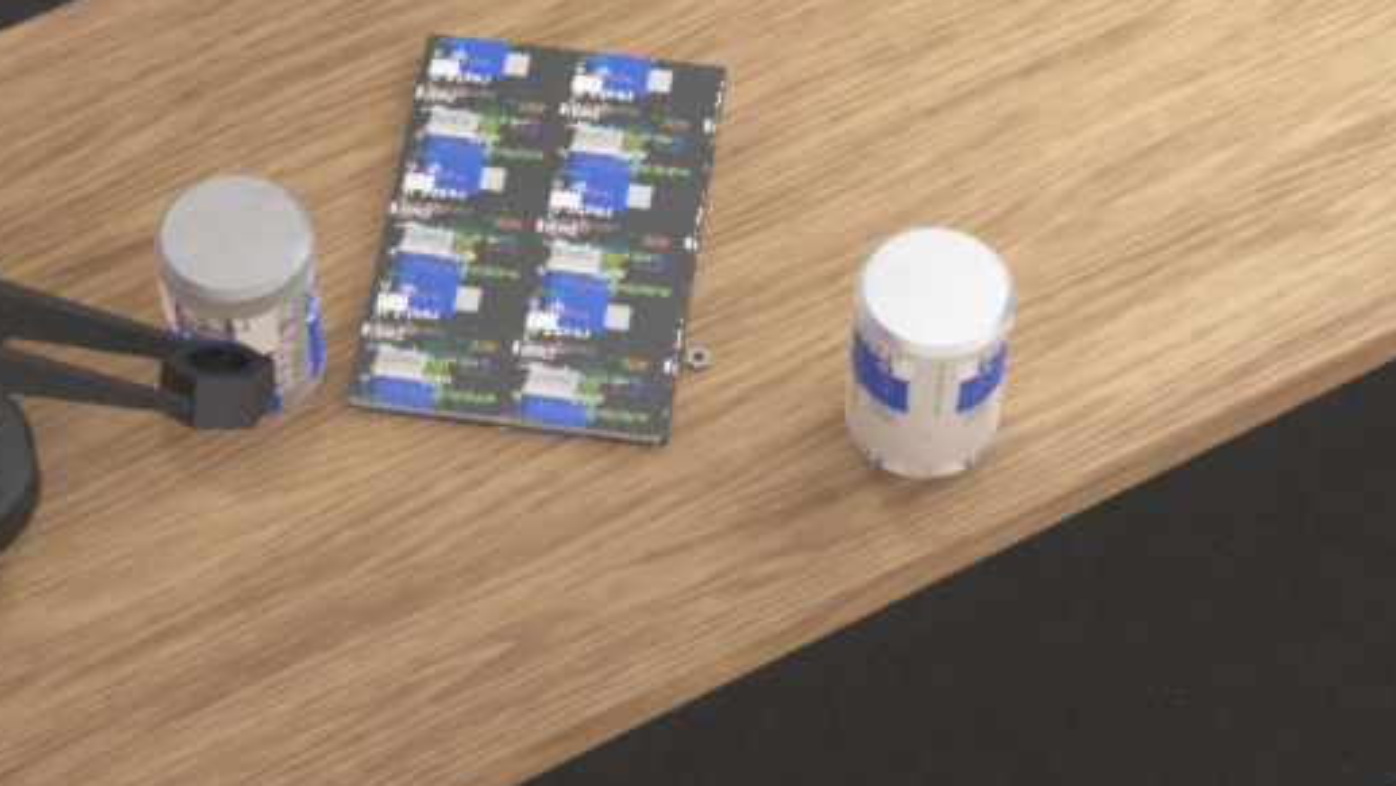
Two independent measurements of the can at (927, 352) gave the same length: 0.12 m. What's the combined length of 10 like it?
1.2 m.
